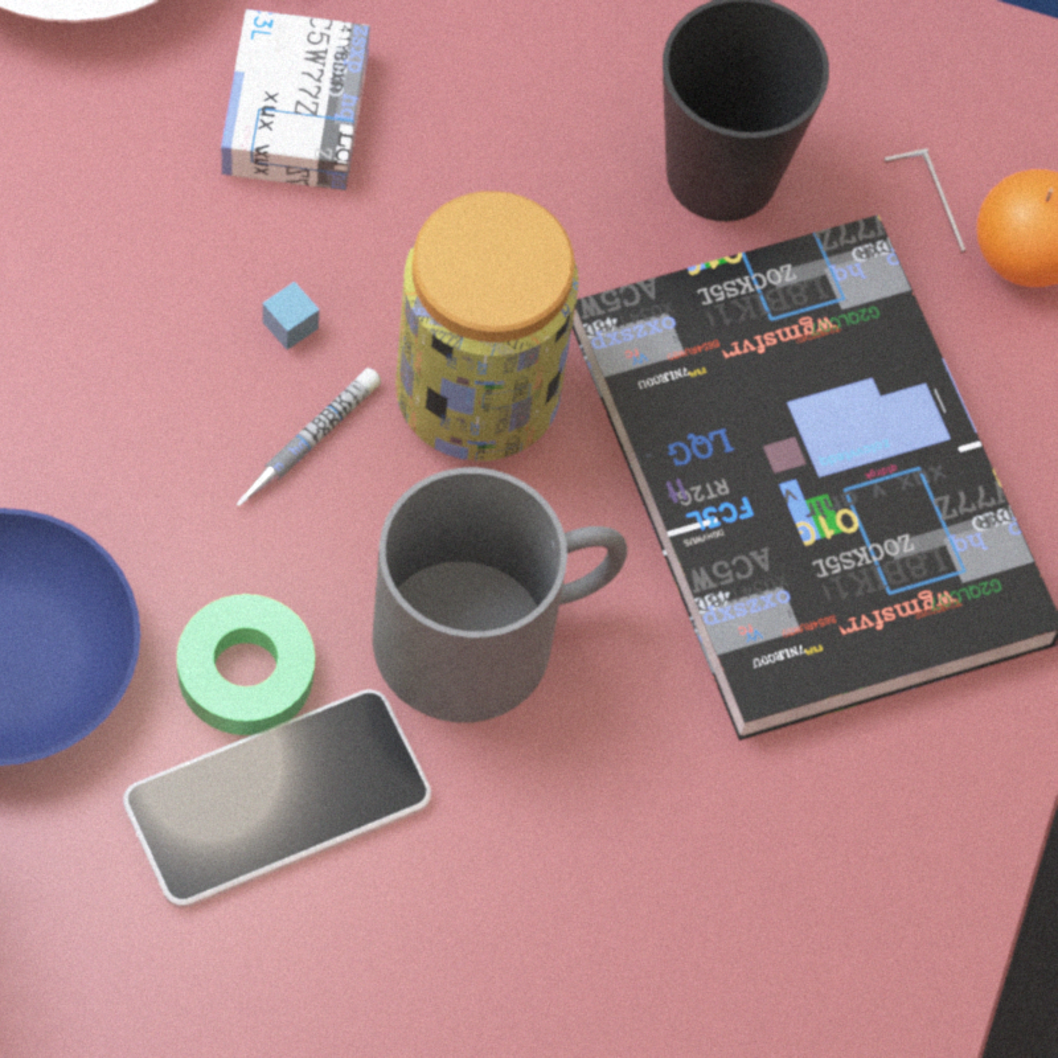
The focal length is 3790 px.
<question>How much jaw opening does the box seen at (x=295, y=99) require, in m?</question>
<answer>Maybe 0.07 m.</answer>
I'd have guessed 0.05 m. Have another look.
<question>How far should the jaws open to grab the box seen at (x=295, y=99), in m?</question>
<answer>Around 0.07 m across.</answer>
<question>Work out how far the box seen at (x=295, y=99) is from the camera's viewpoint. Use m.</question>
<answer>That's 2 m.</answer>
